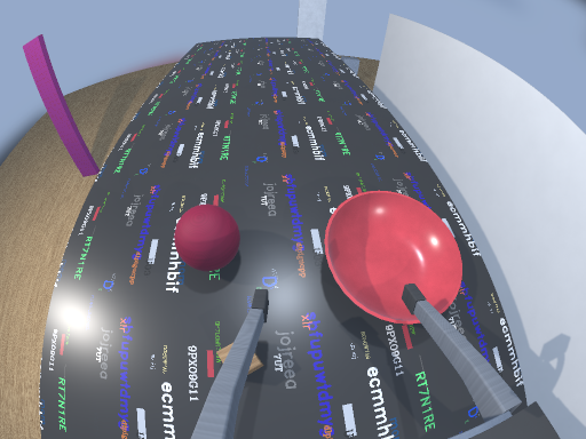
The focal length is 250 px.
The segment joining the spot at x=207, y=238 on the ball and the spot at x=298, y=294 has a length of 0.104 meters.
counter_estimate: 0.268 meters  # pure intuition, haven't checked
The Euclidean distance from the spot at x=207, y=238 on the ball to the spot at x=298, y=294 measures 0.104 meters.
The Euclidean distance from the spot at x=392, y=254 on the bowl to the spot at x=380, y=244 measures 0.018 meters.
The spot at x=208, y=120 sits 0.429 meters from the camera.
